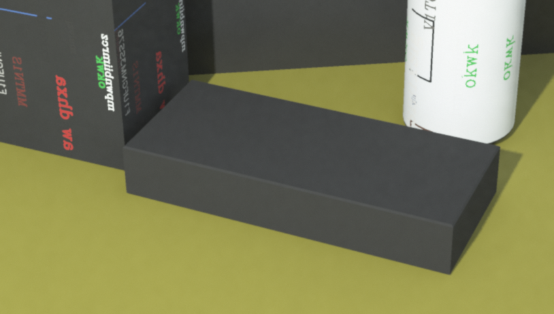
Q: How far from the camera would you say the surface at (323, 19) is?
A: Estimated at 694 mm.
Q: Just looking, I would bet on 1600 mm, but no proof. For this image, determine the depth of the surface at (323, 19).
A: Maybe 694 mm.
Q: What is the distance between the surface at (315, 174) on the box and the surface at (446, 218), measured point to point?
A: It comes to 62 mm.
